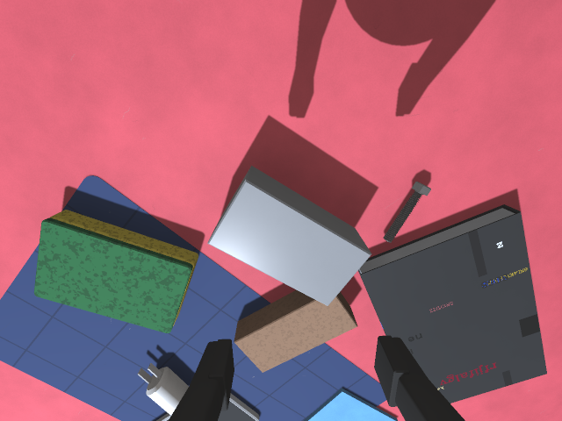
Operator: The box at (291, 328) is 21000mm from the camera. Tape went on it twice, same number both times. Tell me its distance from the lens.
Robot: It looks closer to 236mm, so I'd double-check that 21000mm.
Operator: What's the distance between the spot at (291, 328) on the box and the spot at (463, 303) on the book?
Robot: 153mm
